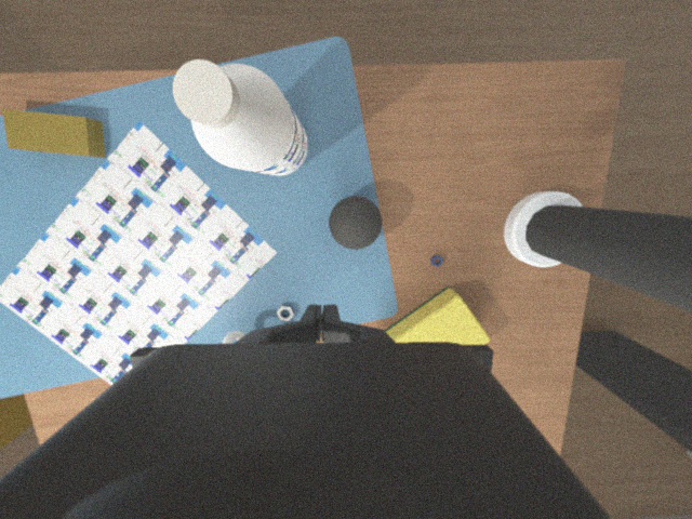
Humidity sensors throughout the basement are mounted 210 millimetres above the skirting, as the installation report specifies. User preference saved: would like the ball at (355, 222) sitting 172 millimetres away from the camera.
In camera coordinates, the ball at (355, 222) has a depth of 314 millimetres.
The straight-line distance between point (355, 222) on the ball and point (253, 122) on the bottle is 149 millimetres.
